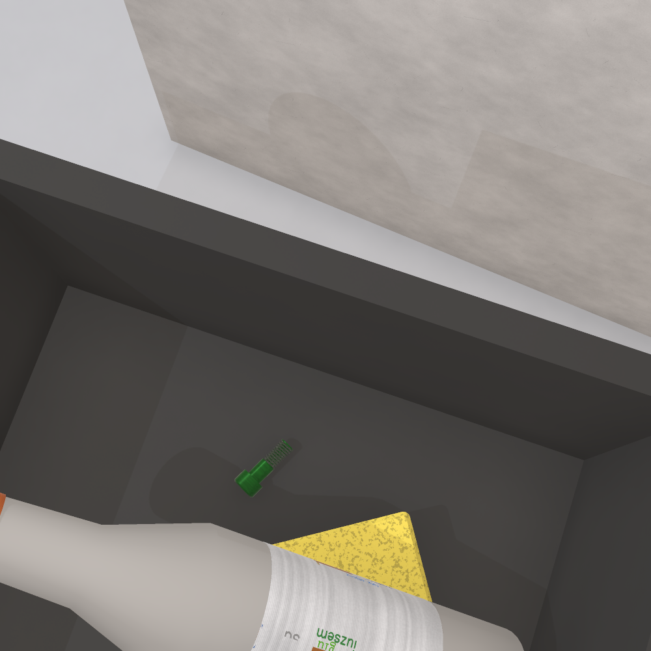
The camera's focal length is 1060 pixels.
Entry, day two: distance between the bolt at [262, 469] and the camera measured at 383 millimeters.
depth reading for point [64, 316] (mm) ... 402
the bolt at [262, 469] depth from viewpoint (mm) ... 383
